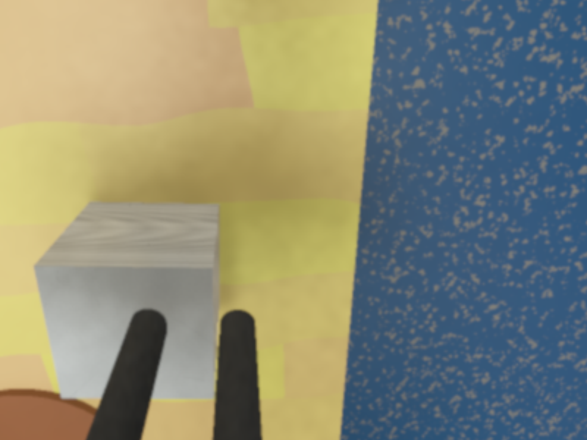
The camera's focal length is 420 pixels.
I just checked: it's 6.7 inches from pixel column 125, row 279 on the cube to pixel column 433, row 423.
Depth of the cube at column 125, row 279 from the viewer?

That's 4.1 inches.

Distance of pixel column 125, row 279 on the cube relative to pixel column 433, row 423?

It comes to 6.7 inches.

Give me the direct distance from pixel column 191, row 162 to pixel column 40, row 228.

I get 2.4 inches.

